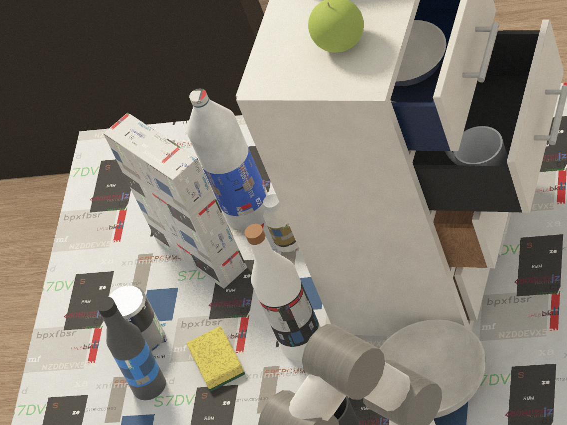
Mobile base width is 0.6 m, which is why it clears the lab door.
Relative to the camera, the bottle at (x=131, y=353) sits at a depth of 3.8 m.
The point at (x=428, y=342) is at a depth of 3.8 m.
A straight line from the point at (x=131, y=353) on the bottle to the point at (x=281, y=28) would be 0.6 m long.
